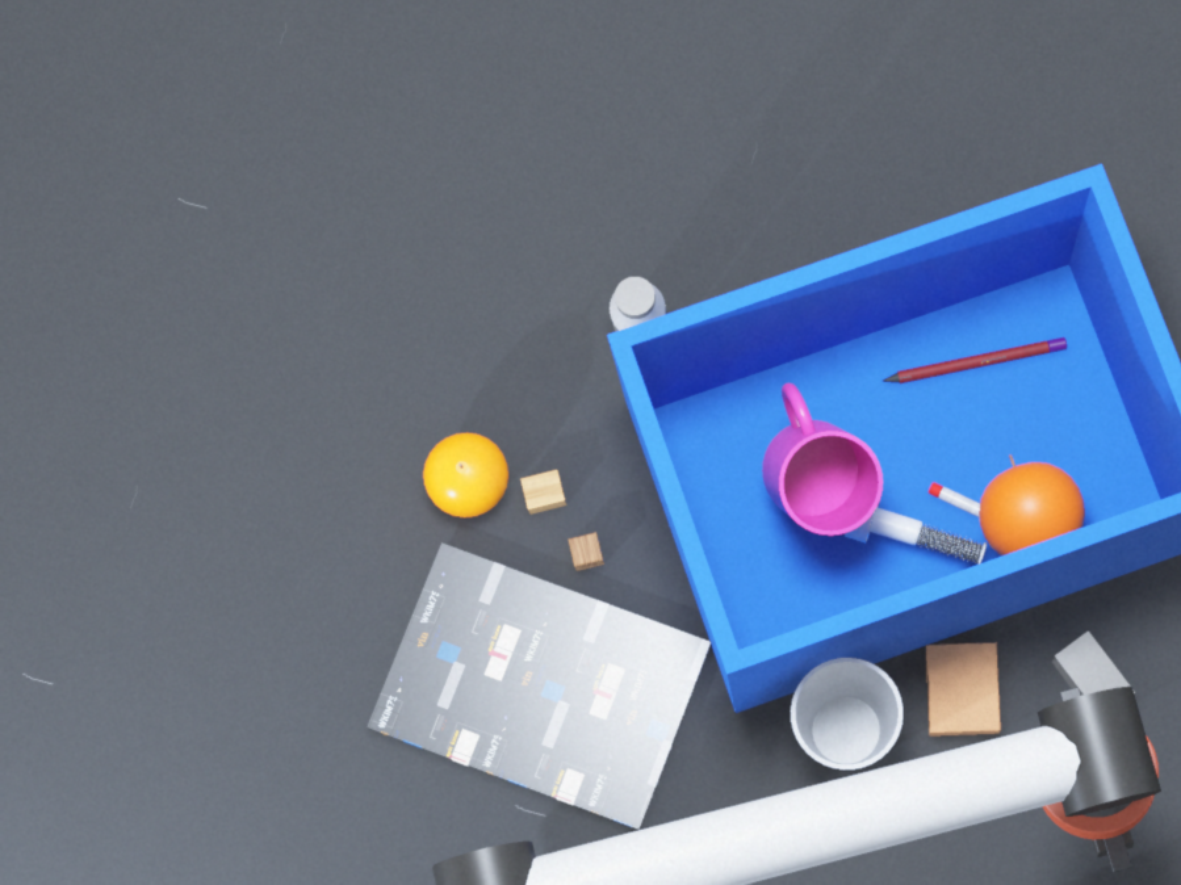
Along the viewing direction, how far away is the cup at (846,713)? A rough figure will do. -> 8 feet
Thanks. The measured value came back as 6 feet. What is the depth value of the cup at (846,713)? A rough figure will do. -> 6 feet
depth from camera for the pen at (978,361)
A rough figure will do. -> 6 feet
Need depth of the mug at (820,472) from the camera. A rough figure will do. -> 6 feet
